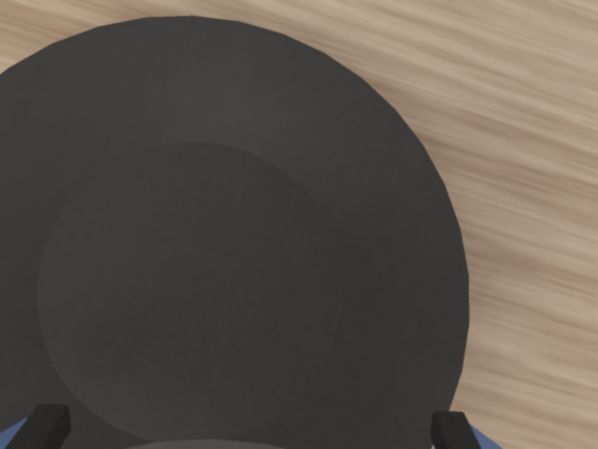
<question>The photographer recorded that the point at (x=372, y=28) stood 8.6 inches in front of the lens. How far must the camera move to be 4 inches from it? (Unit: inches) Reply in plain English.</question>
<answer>Going by the figure you gave, it's 4.6 inches.</answer>
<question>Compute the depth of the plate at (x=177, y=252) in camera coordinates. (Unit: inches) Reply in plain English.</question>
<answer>Relative to the camera, the plate at (x=177, y=252) sits at a depth of 7.3 inches.</answer>
